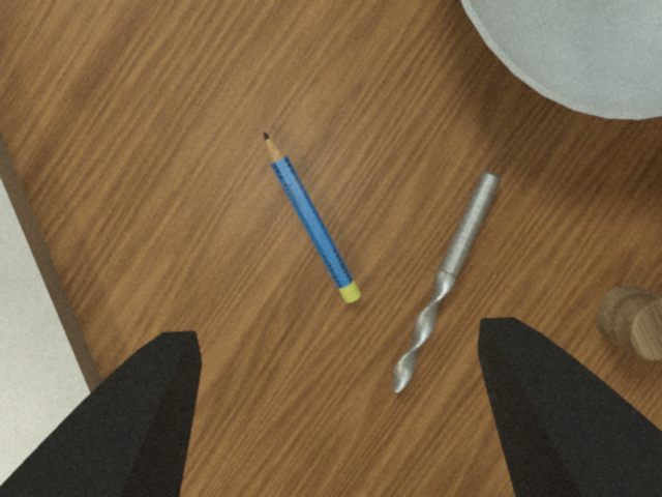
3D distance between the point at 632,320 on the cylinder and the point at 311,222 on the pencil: 16.8cm
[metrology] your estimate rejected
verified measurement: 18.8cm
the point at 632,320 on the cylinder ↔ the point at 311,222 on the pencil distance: 18.8cm
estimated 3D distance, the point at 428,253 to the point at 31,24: 23.1cm
